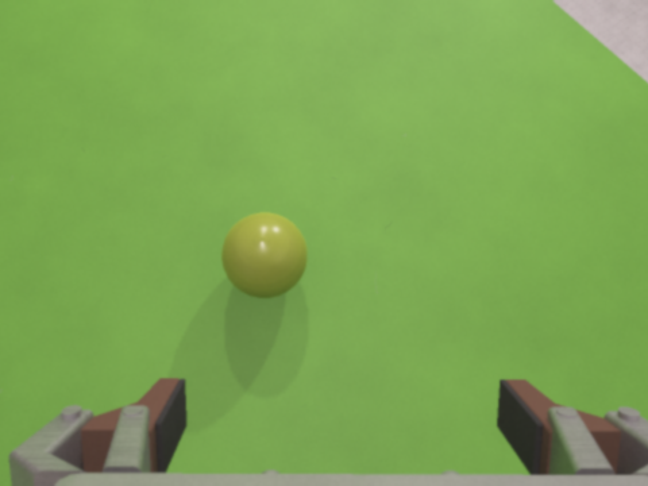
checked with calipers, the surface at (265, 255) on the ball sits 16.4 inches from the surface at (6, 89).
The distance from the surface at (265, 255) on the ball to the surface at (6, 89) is 16.4 inches.
